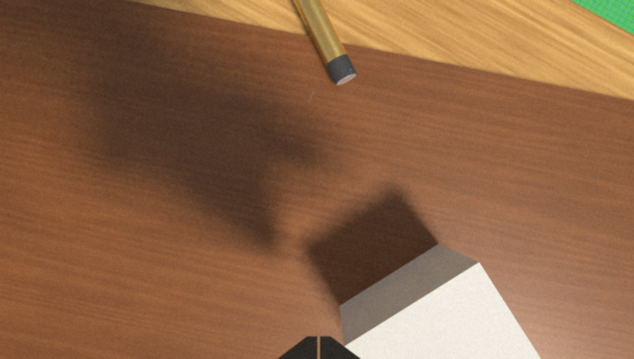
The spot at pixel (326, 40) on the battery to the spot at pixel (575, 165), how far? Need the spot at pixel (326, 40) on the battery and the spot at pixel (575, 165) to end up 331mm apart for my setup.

Somewhere around 121mm.

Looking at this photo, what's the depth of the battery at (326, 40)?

The camera is 187mm from the battery at (326, 40).

